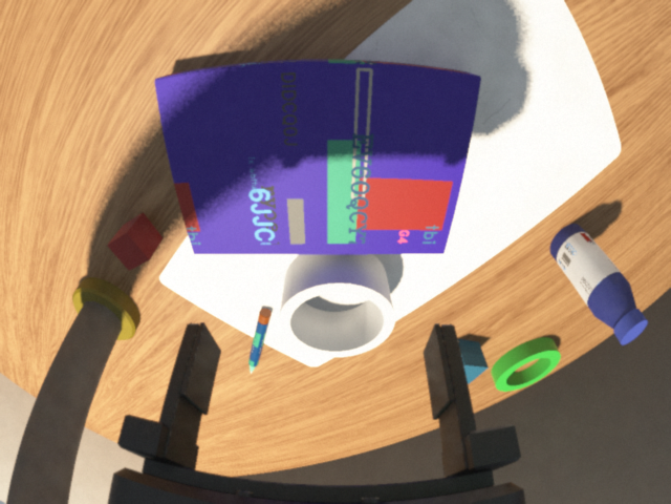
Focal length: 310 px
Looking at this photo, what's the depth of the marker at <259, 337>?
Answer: roughly 31 centimetres
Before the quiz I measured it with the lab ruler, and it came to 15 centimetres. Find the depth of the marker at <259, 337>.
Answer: 15 centimetres
